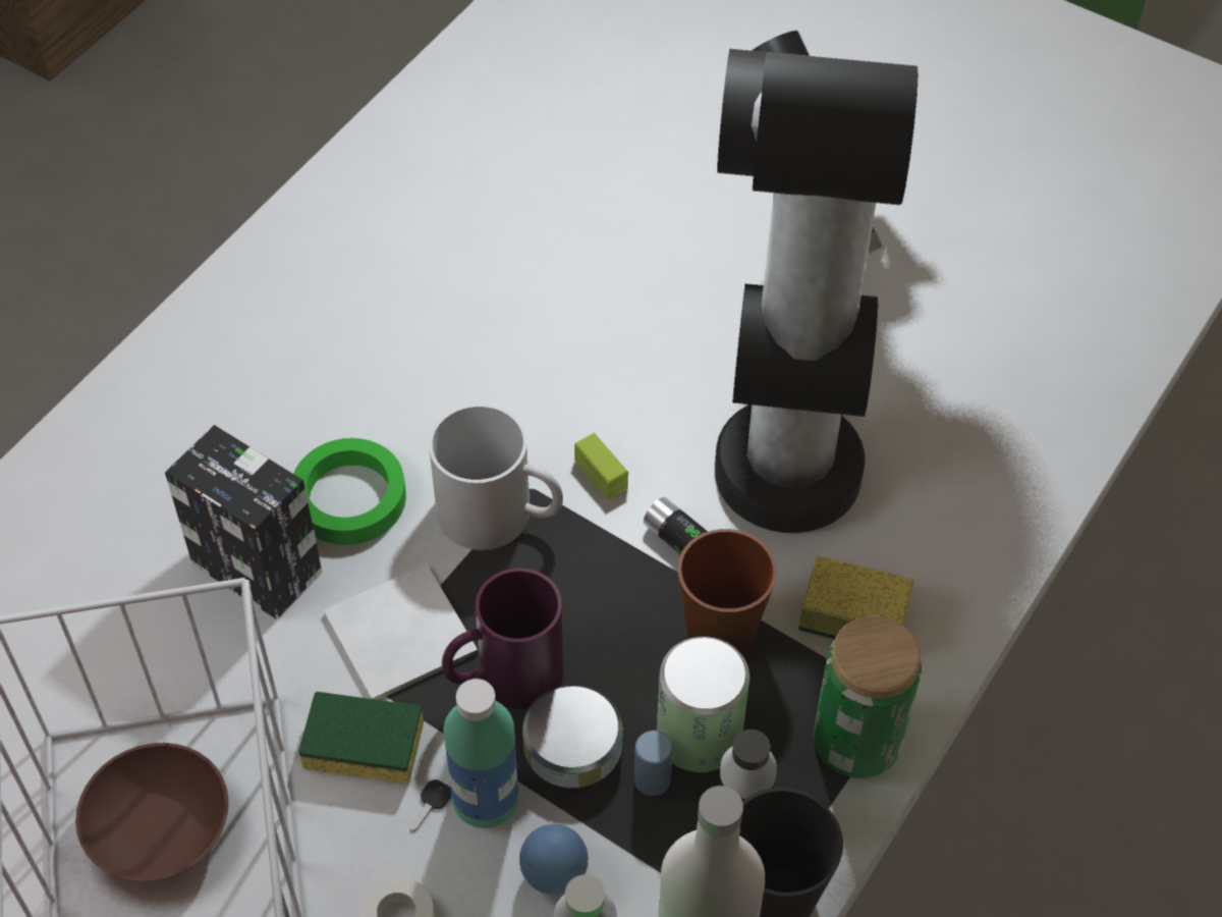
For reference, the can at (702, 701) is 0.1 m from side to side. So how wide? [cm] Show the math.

True size ≈ 10.0 cm (from the question)
So the width is 10.0 cm.
